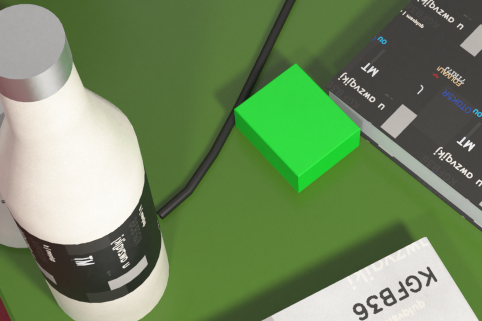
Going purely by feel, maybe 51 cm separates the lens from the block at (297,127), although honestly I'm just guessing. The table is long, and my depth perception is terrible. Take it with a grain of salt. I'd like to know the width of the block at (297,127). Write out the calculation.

Depth ≈ 67.8 cm
Edge pixels: (261, 88), (333, 165)
Apparent size = √((333 − 261)² + (165 − 88)²) = 105 px
Focal length ≈ 1310 px
True size = depth × apparent size / focal length = 67.8 × 105 / 1310 = 5.4 cm
